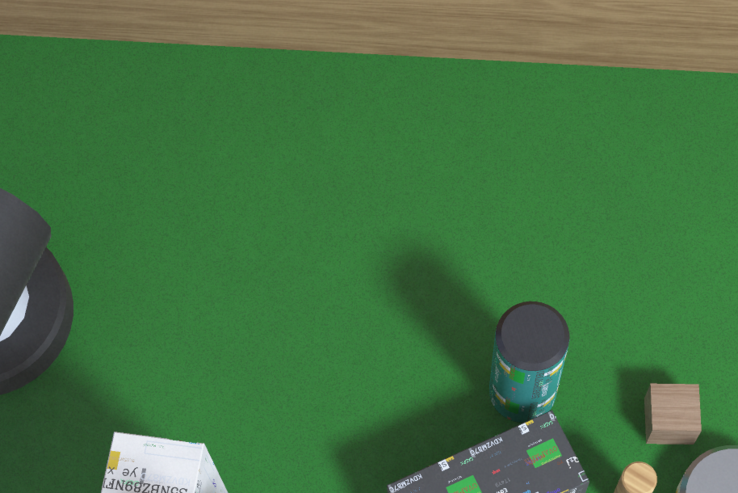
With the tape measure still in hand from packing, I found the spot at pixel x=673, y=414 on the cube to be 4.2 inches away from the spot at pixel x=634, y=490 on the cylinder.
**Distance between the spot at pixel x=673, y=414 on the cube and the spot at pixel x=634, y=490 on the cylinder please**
The 3D distance between the spot at pixel x=673, y=414 on the cube and the spot at pixel x=634, y=490 on the cylinder comes to 4.2 inches.

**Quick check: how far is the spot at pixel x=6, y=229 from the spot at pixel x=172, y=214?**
As the crow flies, the spot at pixel x=6, y=229 to the spot at pixel x=172, y=214 is 9 inches.

